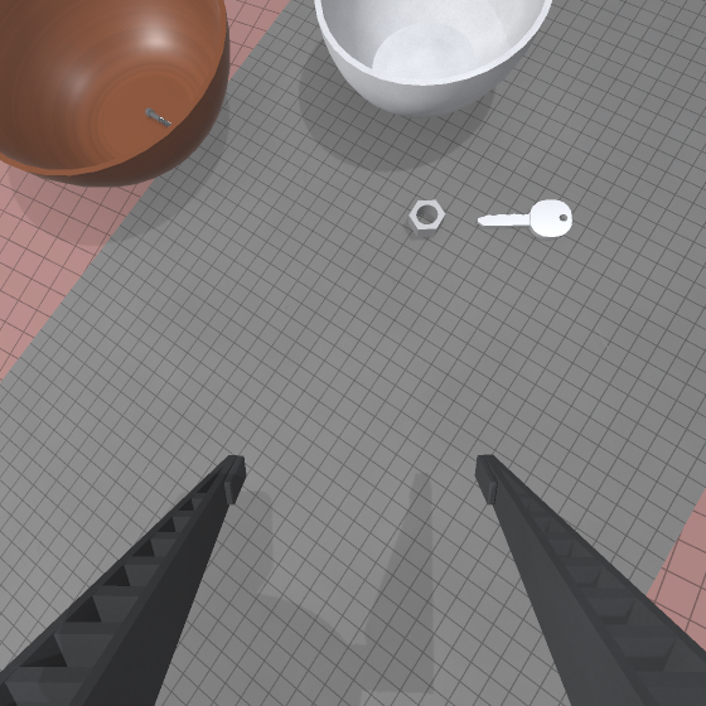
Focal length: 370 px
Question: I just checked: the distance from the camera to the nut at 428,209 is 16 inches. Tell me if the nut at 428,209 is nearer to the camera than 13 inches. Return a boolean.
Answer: false

